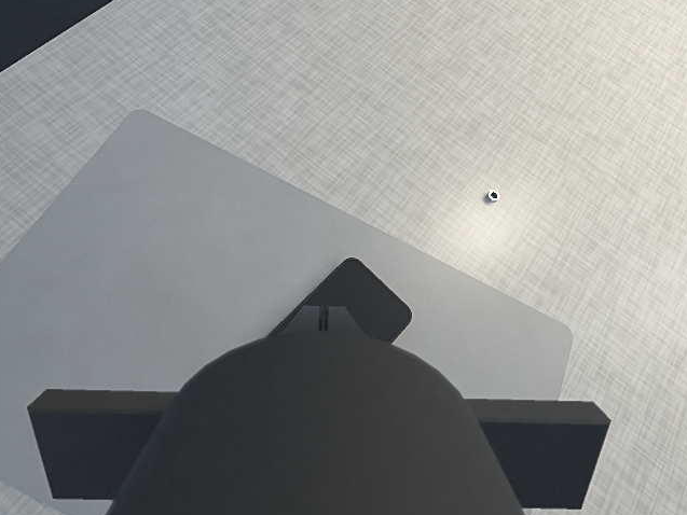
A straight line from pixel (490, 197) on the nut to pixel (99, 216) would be 0.316 m long.
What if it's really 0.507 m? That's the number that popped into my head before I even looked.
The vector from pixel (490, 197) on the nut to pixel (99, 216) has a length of 0.316 m.
